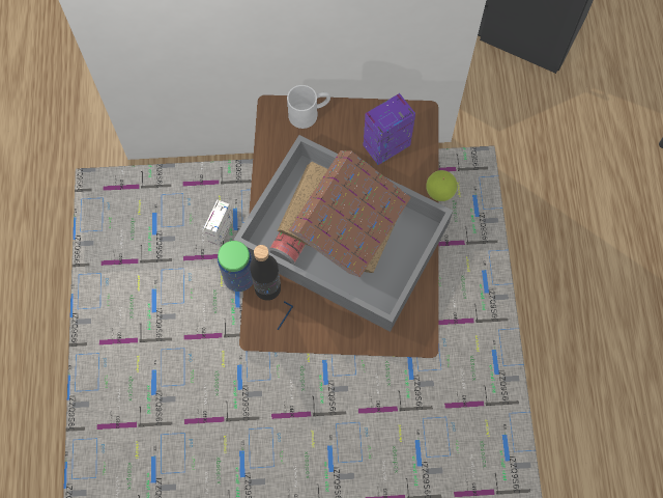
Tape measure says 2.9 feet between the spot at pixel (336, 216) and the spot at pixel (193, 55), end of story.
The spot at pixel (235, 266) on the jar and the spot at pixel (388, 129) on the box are 1.8 feet apart.
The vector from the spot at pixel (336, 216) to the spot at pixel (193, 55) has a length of 2.9 feet.
